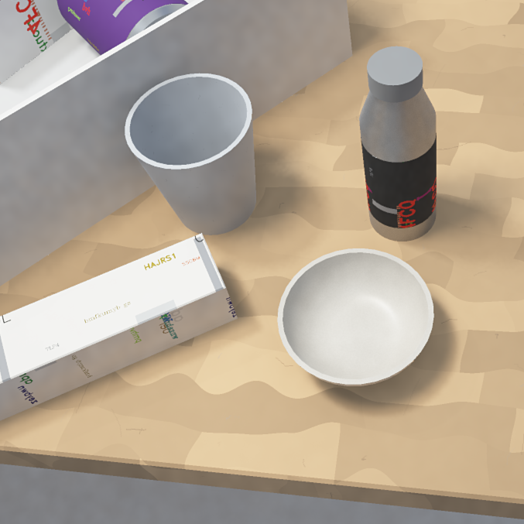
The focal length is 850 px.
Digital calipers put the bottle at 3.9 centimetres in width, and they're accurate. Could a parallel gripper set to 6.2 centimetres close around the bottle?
Yep
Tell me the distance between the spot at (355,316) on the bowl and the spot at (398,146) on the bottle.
10.1 centimetres
